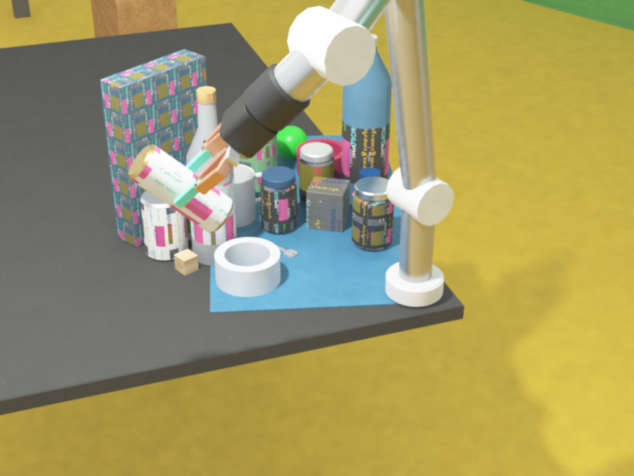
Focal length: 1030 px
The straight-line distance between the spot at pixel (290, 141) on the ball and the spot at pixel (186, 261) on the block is 436 mm.
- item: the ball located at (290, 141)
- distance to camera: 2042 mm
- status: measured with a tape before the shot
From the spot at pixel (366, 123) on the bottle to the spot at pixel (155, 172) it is 633 mm.
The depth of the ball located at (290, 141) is 2042 mm.
